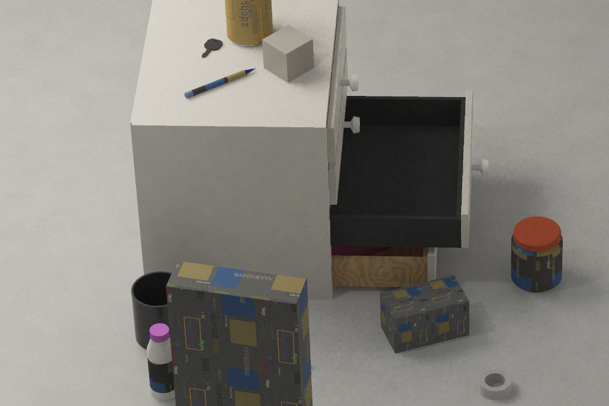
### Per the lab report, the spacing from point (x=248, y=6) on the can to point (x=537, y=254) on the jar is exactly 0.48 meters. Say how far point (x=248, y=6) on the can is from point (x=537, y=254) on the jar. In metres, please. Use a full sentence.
Going straight from point (x=248, y=6) on the can to point (x=537, y=254) on the jar covers 0.48 m.

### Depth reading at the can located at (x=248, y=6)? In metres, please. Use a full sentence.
Along the camera's viewing axis, the can located at (x=248, y=6) is 3.74 m out.

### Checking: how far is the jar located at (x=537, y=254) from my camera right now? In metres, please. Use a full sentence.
The range from the camera to the jar located at (x=537, y=254) is 3.78 m.

